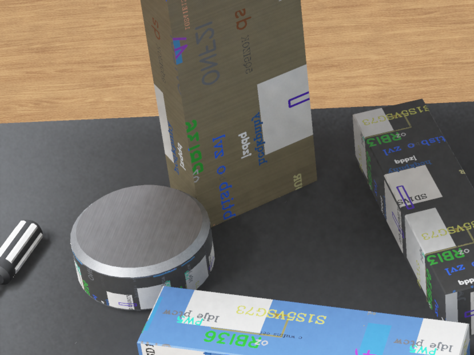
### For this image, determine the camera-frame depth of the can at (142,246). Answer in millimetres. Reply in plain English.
It's roughly 1087 mm from the lens.

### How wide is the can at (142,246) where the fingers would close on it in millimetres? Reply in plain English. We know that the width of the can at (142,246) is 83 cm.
It looks closer to 83 mm, so I'd double-check that 83 cm.

